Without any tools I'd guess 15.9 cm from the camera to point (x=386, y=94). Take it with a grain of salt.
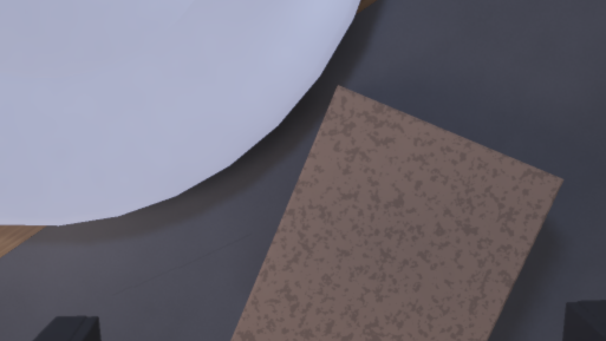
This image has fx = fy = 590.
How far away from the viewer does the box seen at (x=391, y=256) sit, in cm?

17.3 cm

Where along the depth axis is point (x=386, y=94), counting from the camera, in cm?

22 cm

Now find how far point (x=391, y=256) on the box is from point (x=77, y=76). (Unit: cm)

13.4 cm

